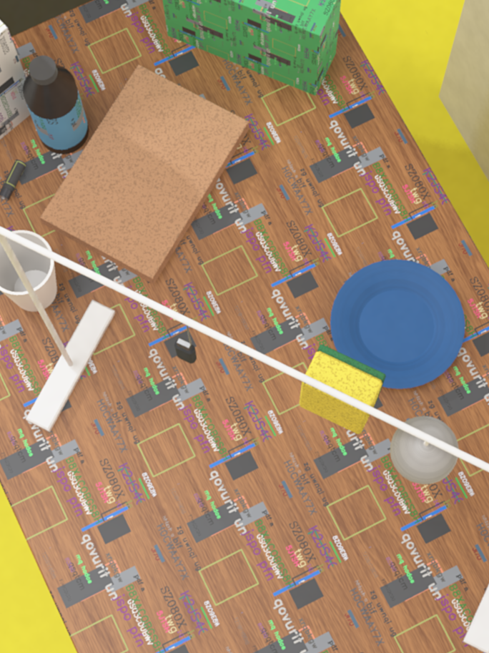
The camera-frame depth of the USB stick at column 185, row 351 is 125.8 cm.
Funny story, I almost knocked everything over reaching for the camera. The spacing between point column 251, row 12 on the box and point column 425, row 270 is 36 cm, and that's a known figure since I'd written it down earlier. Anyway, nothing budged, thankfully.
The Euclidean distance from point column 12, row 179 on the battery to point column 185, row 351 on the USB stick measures 54.4 cm.
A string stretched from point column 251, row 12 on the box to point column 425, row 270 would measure 36 cm.
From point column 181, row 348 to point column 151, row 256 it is 42.8 cm.
